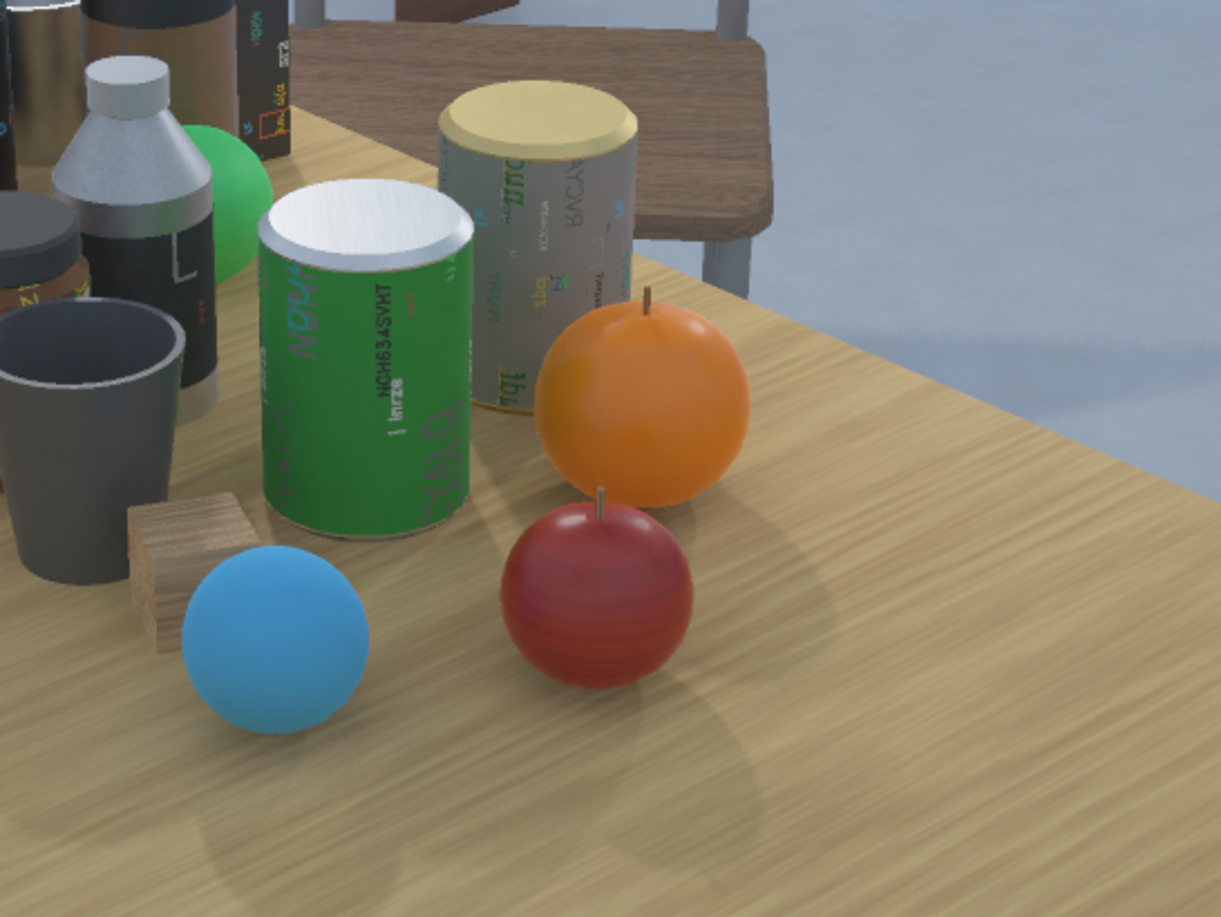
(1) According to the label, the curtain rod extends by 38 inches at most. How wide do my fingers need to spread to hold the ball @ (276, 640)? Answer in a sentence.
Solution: Measured across, the ball @ (276, 640) comes to 2.2 inches.
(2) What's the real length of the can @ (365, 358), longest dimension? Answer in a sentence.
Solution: Along its longest axis, the can @ (365, 358) measures 5 inches.
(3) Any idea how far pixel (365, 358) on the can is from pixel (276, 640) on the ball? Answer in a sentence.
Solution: As the crow flies, pixel (365, 358) on the can to pixel (276, 640) on the ball is 5.5 inches.
